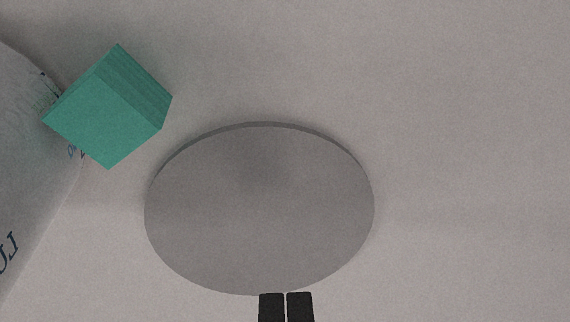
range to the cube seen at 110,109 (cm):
10.8
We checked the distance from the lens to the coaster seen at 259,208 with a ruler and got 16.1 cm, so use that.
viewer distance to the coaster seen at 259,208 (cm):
16.1
